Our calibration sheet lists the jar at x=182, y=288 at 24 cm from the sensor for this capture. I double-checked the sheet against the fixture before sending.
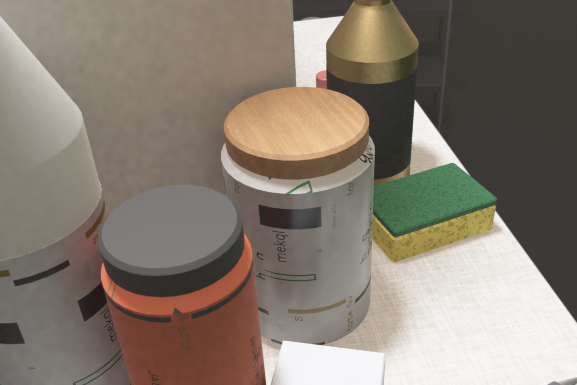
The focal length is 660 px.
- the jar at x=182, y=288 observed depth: 24 cm
